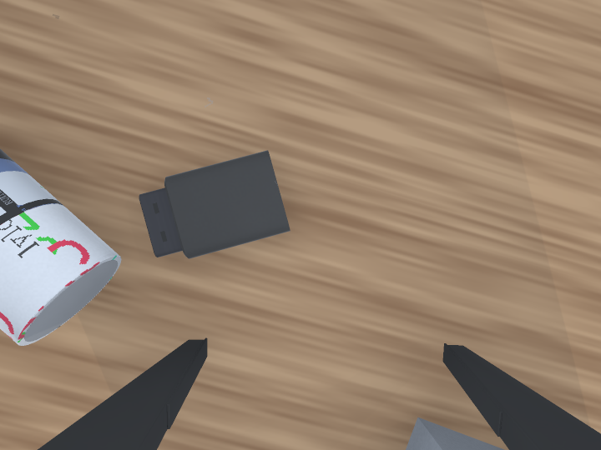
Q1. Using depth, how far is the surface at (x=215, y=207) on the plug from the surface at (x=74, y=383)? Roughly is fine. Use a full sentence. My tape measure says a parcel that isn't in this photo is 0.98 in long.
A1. Between the surface at (x=215, y=207) on the plug and the surface at (x=74, y=383), the distance is 3 in.

